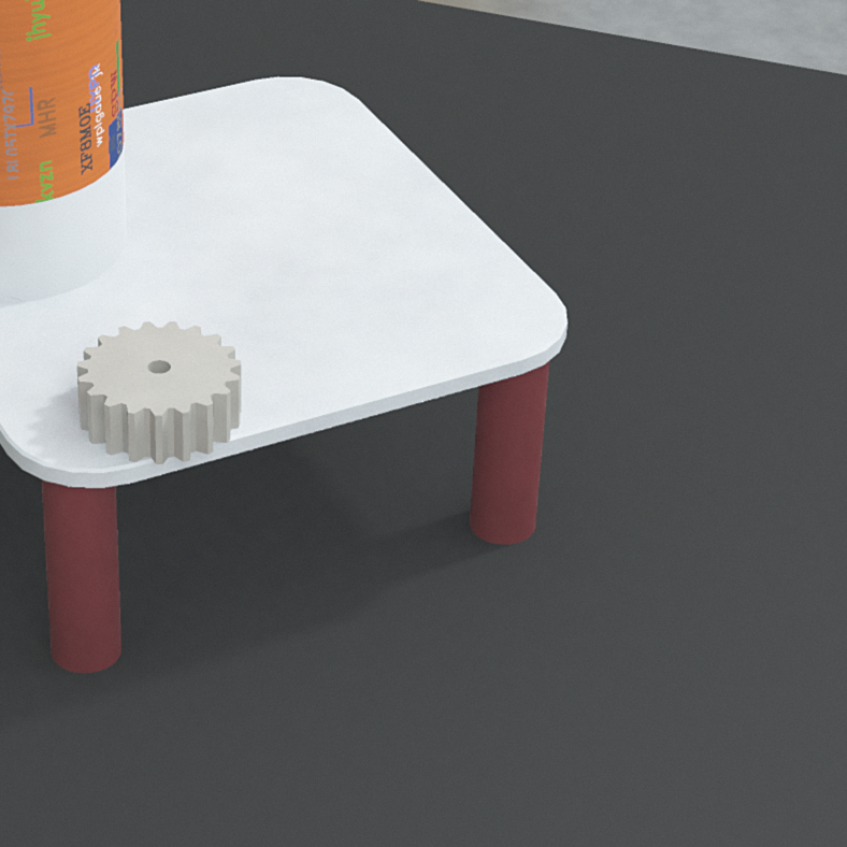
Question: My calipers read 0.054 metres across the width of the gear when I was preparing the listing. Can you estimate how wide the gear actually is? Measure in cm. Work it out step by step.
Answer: Real span = 5.4 cm (given)
There's nothing to calculate: the width is 5.4 cm.
